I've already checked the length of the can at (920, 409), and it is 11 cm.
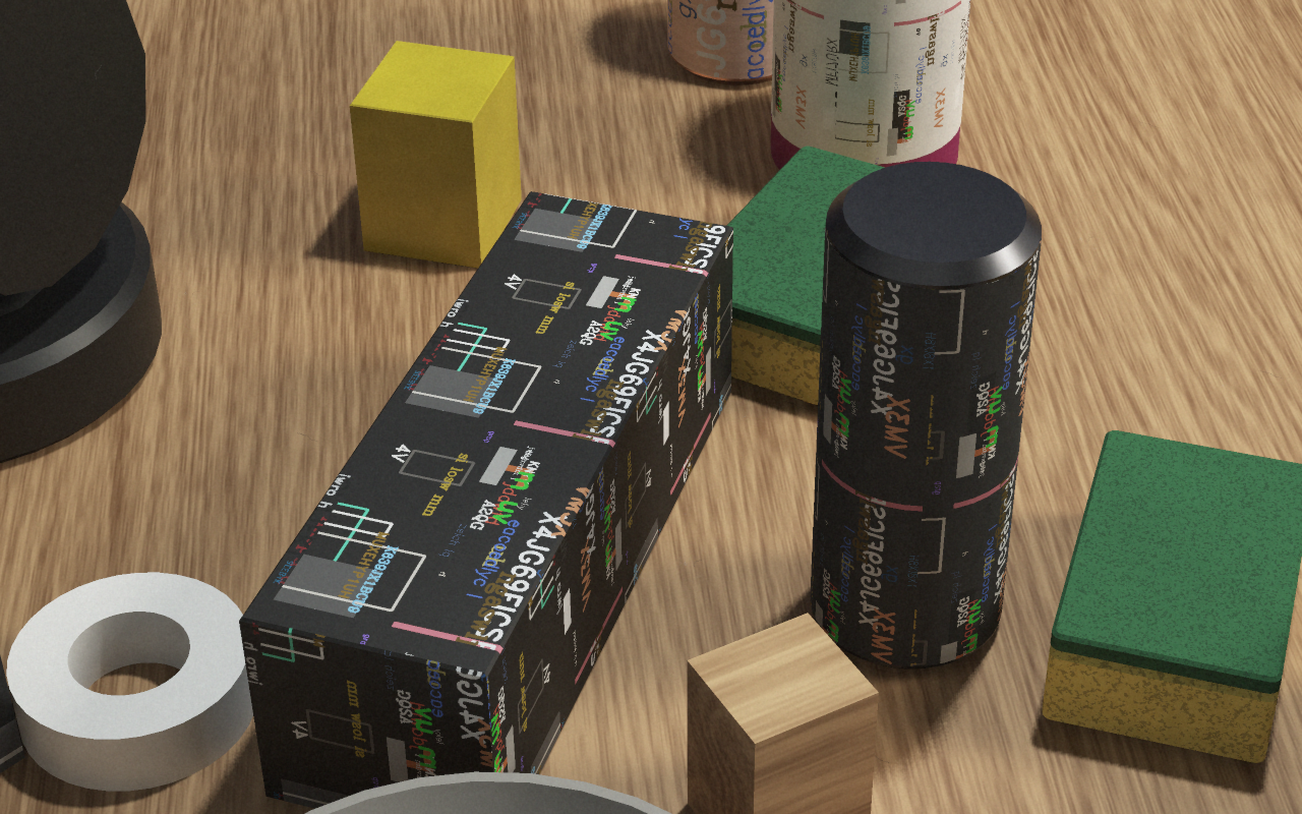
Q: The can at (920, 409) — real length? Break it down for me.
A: Real size ~ 11.0 cm (your figure)
Answer: 11.0 cm
